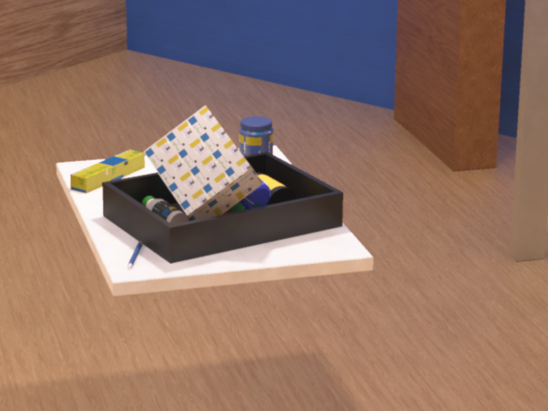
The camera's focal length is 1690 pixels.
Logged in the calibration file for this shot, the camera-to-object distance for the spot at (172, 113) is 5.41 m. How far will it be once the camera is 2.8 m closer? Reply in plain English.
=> It works out to 2.61 m.
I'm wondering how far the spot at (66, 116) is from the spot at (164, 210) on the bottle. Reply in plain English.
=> The Euclidean distance from the spot at (164, 210) on the bottle to the spot at (66, 116) measures 2.53 m.
